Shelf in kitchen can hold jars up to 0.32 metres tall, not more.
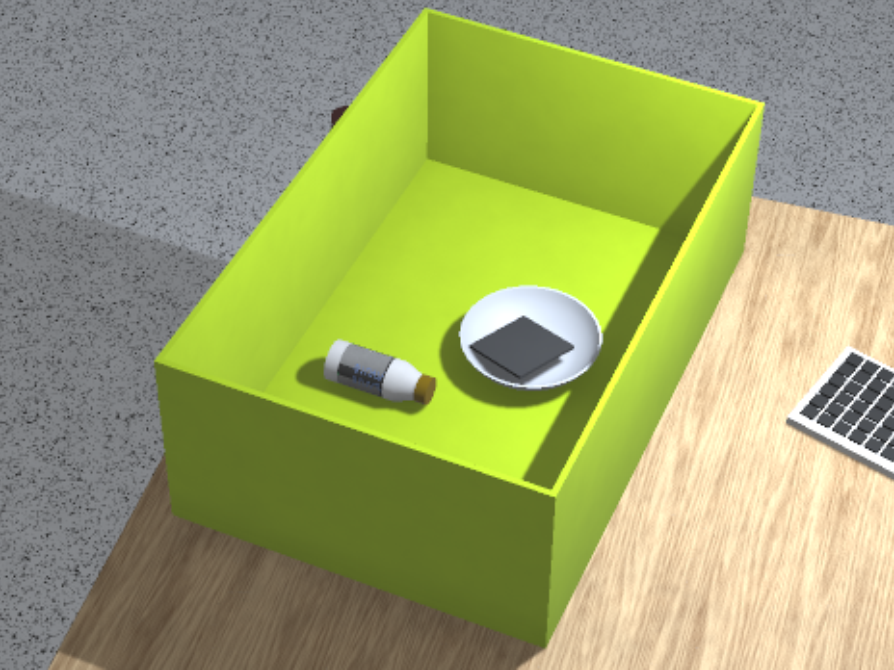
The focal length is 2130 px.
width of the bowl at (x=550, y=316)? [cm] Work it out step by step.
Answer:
Distance ≈ 227.7 cm
Endpoints: (461, 338), (600, 338)
Apparent span = 600 - 461 = 139 px
Actual span = distance · apparent span / focal length = 227.7 · 139 / 2130 = 14.9 cm
